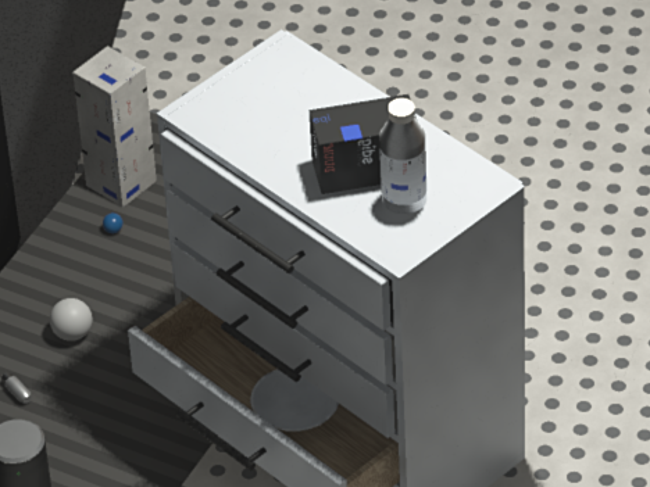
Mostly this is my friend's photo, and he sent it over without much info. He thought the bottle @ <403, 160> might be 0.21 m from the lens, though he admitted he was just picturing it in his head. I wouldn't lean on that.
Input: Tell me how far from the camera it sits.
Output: The depth of the bottle @ <403, 160> is 4.18 m.
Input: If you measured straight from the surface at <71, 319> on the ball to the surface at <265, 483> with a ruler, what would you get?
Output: The segment joining the surface at <71, 319> on the ball and the surface at <265, 483> has a length of 0.37 m.
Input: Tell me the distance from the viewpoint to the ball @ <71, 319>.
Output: Along the camera's viewing axis, the ball @ <71, 319> is 4.74 m out.
